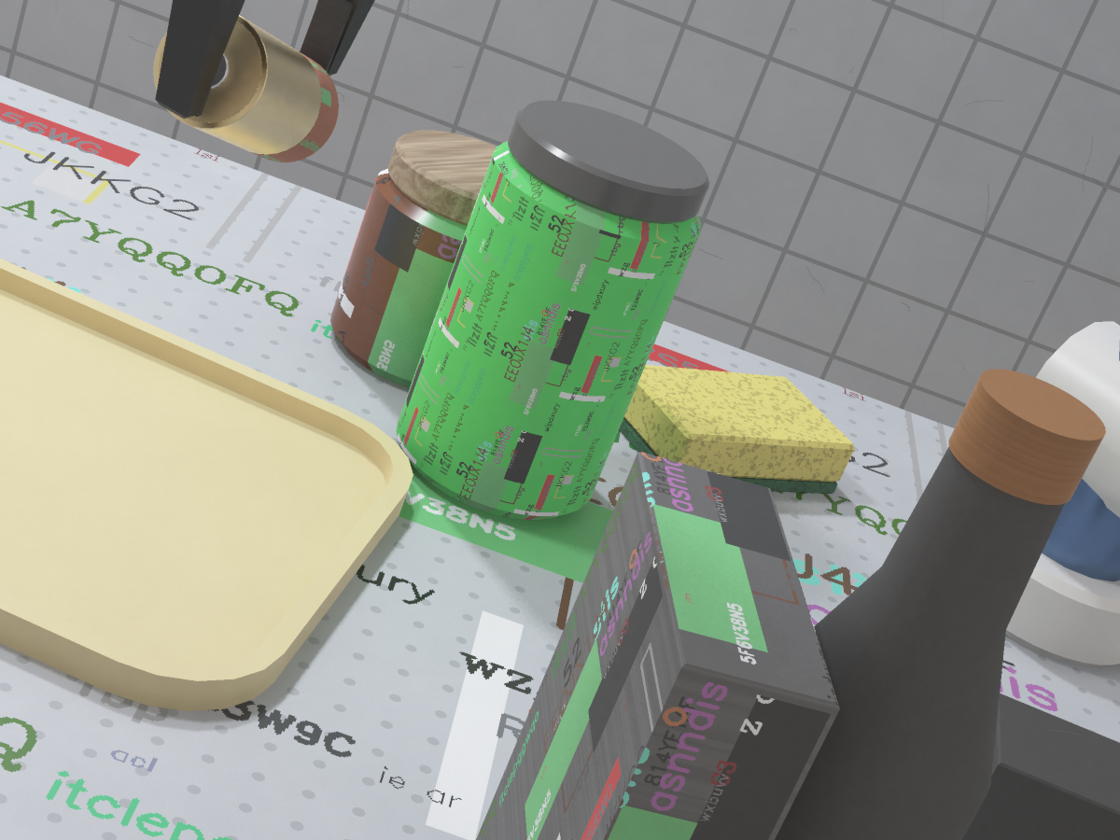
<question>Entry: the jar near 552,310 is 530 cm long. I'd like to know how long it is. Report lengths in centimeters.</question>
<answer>About 16.6 cm, going by the photo. Is 530 cm a typo?</answer>
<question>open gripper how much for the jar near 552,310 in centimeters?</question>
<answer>8.4 cm</answer>
